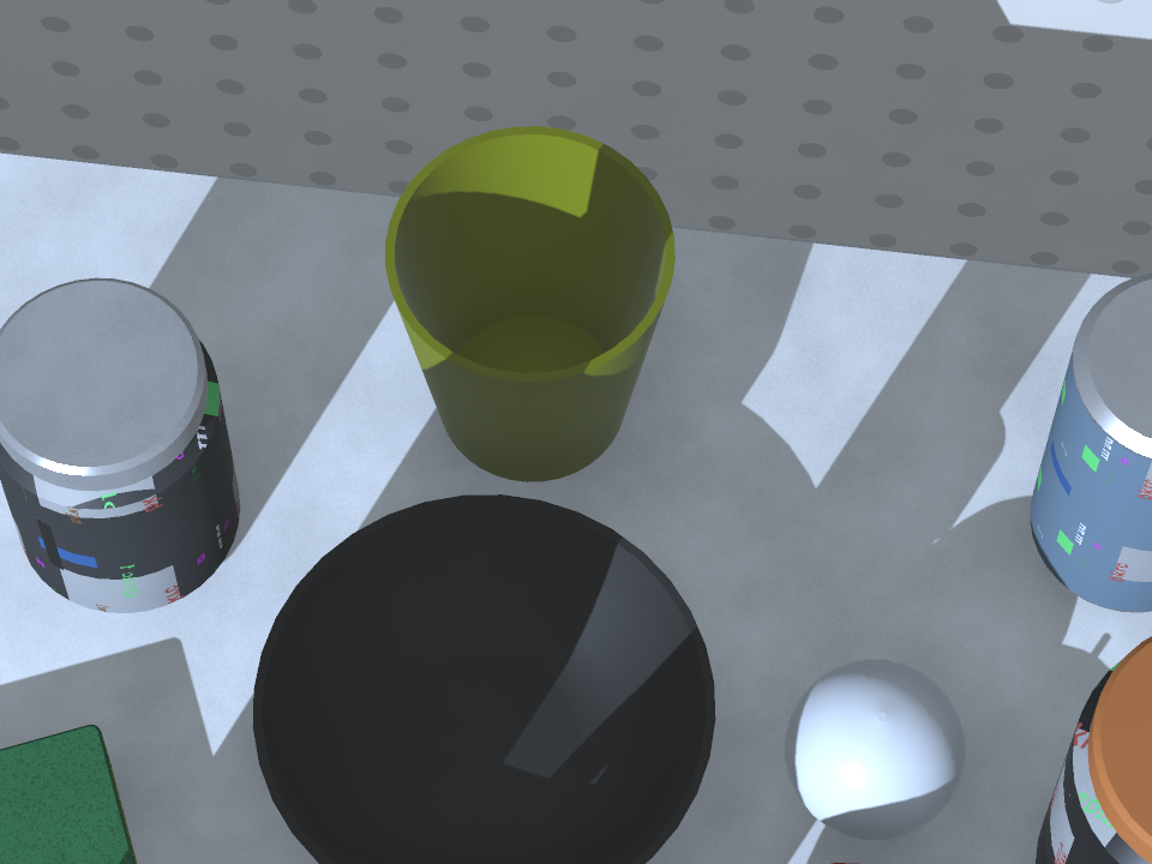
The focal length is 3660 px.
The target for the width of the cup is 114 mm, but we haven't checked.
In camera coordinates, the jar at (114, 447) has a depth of 1110 mm.
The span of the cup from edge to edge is 87 mm.
